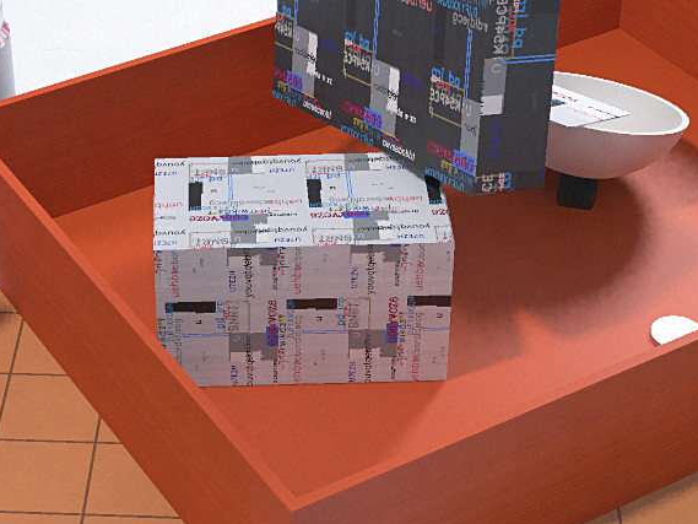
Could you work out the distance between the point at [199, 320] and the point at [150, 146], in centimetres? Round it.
~16 cm
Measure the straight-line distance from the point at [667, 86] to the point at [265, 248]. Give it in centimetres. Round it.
~33 cm
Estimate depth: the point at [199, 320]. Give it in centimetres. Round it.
~83 cm
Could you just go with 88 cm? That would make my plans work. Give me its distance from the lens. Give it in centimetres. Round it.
~83 cm
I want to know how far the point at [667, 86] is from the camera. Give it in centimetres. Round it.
~105 cm
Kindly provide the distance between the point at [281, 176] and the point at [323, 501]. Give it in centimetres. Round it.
~20 cm
